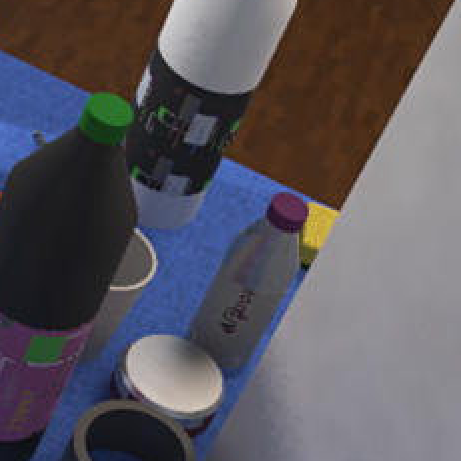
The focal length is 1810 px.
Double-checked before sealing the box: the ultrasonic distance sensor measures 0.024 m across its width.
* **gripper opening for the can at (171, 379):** 0.08 m
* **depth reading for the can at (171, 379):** 1.36 m
